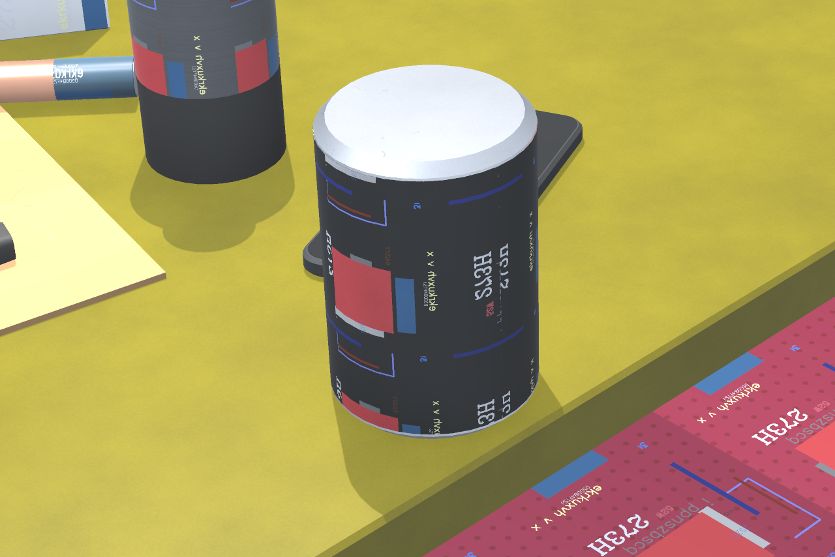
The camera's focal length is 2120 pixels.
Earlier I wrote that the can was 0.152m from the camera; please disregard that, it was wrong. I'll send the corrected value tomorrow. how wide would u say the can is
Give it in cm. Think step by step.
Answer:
Distance from the camera ≈ 71.0 cm
Edge pixels: (322, 254), (538, 249)
Apparent span = √((538 - 322)² + (254 - 249)²) = 216 px
Real span = distance from the camera · apparent span / focal length = 71.0 · 216 / 2120 = 7.2 cm
